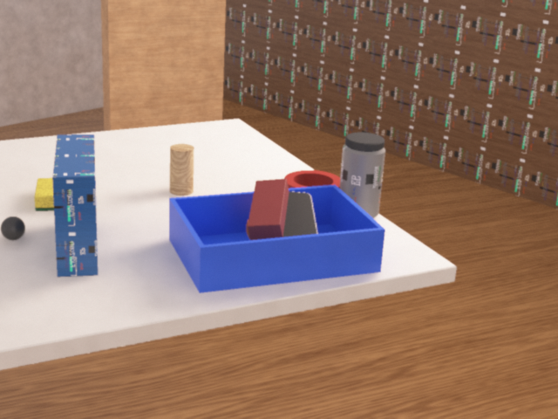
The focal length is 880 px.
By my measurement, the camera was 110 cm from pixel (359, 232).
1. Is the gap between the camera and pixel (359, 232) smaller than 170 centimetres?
yes
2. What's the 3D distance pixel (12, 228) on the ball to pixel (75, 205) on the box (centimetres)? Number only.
15
